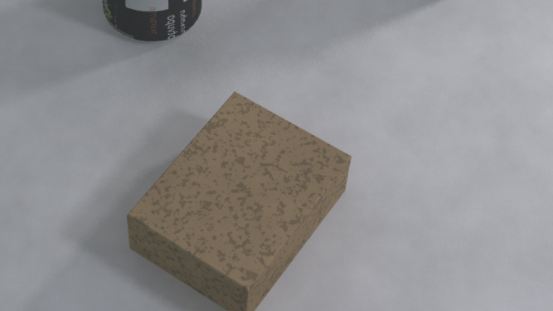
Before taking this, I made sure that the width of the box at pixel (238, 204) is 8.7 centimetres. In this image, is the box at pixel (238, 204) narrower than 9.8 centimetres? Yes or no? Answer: yes
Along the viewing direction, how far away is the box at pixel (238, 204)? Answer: The camera is 65.6 centimetres from the box at pixel (238, 204).
